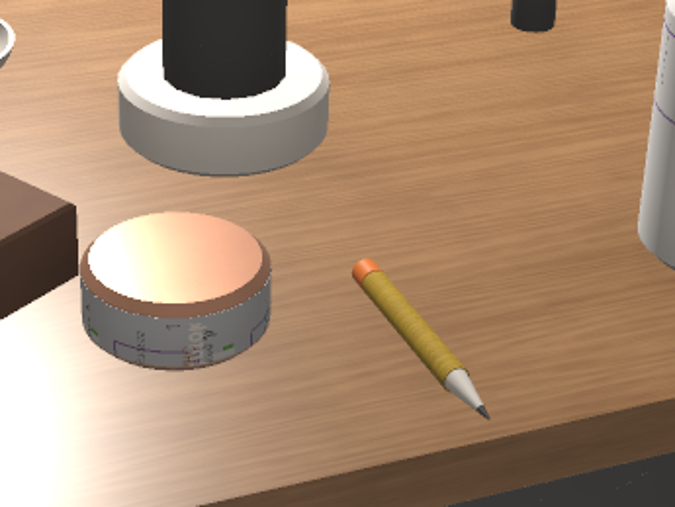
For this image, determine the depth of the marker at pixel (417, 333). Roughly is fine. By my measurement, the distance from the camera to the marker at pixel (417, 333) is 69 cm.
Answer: The distance between the lens and the marker at pixel (417, 333) is 69 cm.
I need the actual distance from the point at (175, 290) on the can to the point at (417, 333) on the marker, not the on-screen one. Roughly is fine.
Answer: The 3D distance between the point at (175, 290) on the can and the point at (417, 333) on the marker comes to 9 cm.
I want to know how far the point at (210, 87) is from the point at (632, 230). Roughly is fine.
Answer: The 3D distance between the point at (210, 87) and the point at (632, 230) comes to 18 cm.
